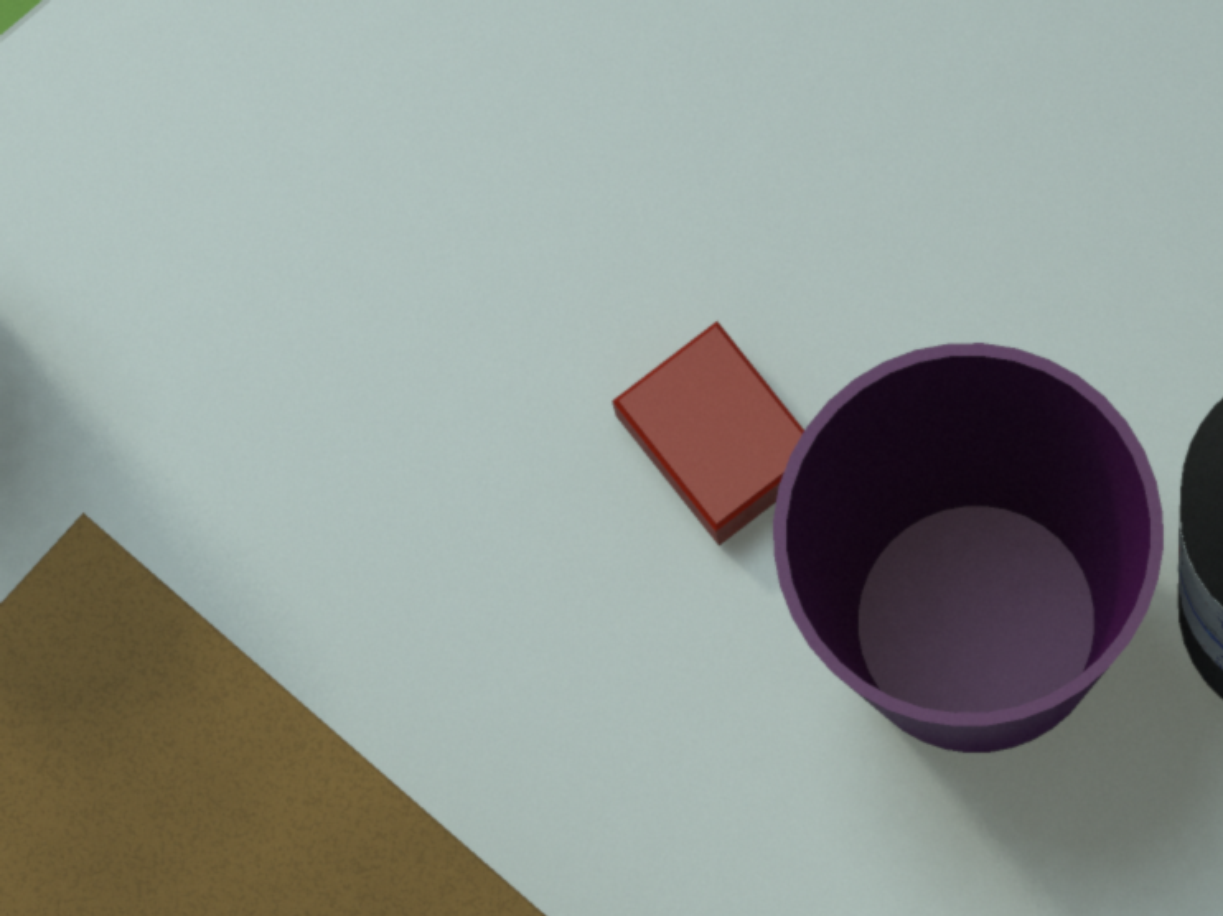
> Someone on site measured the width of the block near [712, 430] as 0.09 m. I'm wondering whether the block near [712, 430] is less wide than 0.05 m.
nope
